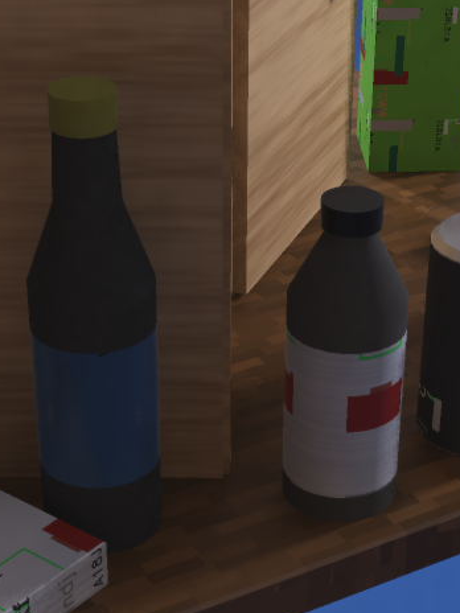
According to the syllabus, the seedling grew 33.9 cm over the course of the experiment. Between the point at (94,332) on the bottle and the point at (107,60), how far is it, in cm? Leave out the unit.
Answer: 12.4
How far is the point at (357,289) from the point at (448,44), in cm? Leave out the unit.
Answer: 44.5
